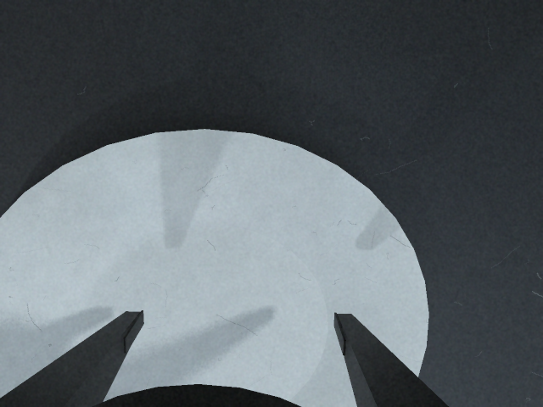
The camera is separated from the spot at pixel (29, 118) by 162 millimetres.
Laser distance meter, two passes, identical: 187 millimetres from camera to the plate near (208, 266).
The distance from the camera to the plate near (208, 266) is 187 millimetres.
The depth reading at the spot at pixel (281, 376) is 211 millimetres.
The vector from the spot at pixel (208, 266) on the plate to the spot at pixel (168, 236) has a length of 22 millimetres.
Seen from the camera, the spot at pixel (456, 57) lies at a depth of 176 millimetres.
